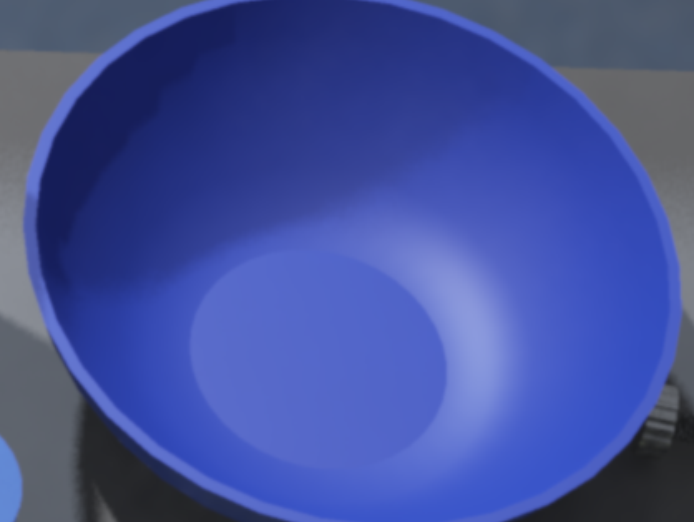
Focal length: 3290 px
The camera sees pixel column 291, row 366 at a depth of 84 cm.
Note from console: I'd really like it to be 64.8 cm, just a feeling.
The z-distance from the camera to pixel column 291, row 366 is 84 cm.
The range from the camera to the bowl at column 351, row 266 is 86.2 cm.
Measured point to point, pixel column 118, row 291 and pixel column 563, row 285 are 11.5 cm apart.
